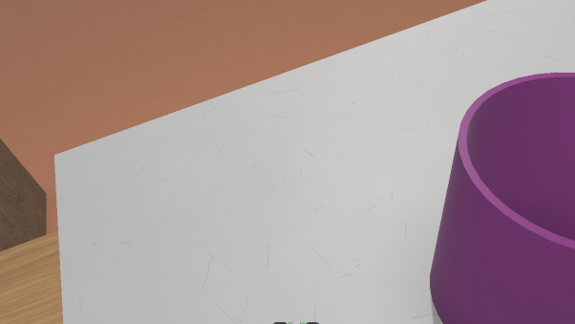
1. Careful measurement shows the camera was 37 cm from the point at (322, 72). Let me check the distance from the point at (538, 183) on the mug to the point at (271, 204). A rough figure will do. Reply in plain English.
The direct distance between the point at (538, 183) on the mug and the point at (271, 204) works out to 15 cm.
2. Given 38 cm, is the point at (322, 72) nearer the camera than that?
Yes
